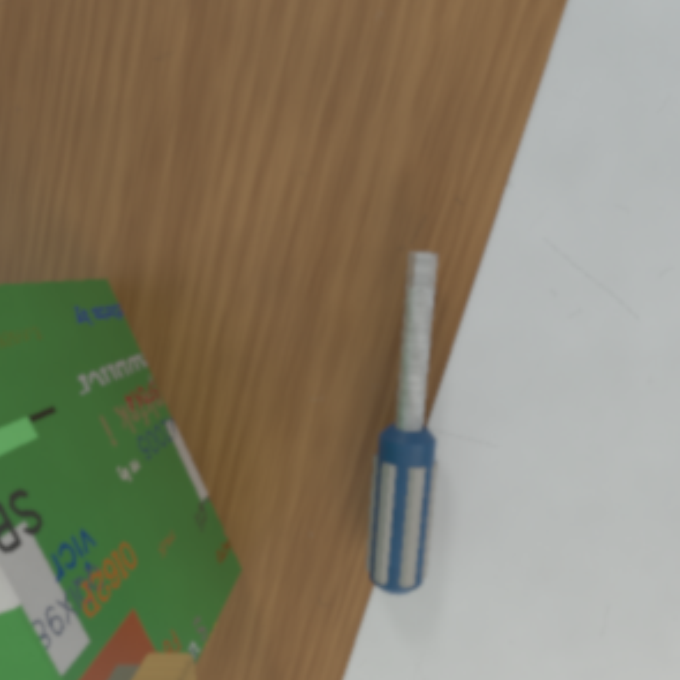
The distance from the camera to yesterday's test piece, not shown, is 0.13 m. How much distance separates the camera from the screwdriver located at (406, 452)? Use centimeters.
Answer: Roughly 18.5cm from the viewpoint.
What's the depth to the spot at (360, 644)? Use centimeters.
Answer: 21.4cm.
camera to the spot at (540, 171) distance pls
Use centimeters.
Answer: The depth is 19.2cm.
